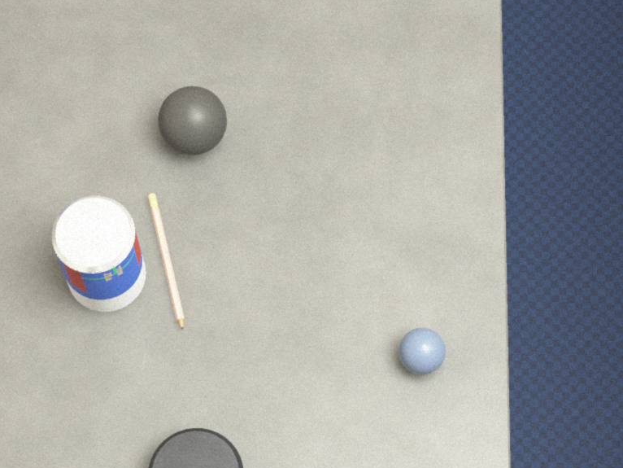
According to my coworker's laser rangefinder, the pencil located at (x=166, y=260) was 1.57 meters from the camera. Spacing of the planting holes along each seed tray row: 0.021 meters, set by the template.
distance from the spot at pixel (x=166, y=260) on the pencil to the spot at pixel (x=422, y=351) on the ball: 0.26 meters
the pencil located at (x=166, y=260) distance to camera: 1.57 meters
